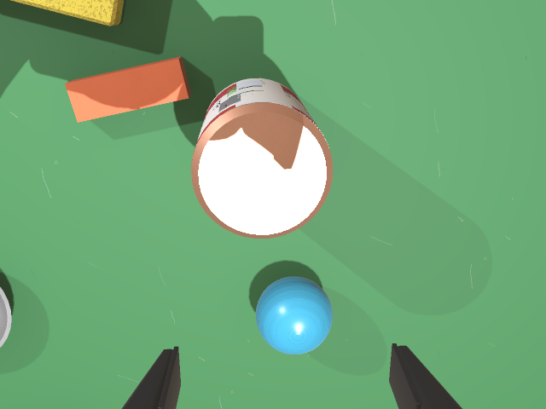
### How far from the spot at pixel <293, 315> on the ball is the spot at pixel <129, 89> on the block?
It comes to 186 mm.

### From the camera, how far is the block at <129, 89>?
Estimated at 350 mm.

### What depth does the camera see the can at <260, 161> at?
277 mm or so.

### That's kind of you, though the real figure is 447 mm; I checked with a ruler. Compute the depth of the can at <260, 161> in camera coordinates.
447 mm, as you mentioned.

